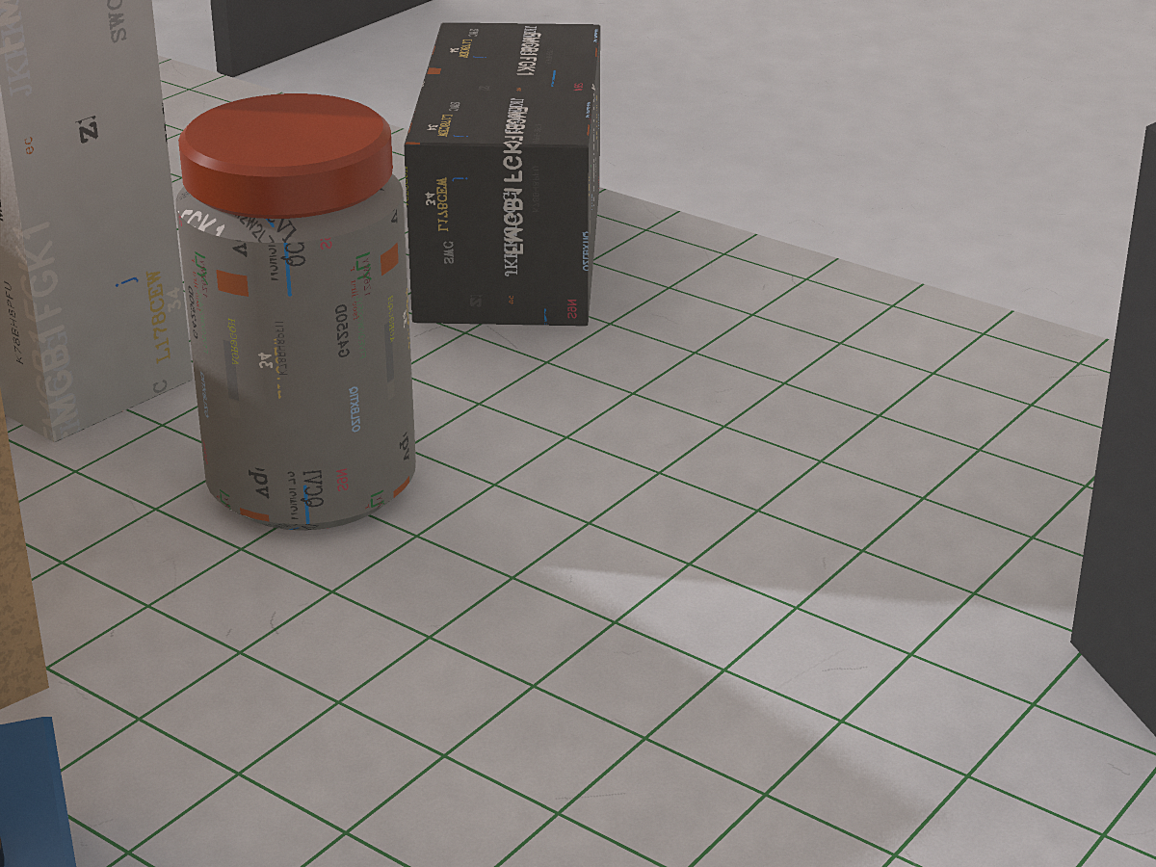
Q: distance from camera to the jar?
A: Looks like 55.6 centimeters.
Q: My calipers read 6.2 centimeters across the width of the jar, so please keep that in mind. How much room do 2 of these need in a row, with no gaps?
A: Going by the figure you gave, it's 12.4 centimeters.
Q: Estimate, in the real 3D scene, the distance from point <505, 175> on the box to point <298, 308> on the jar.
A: 14.8 centimeters
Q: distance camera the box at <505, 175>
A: It's 68.6 centimeters away.
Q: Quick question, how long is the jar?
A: It's 12.5 centimeters long.
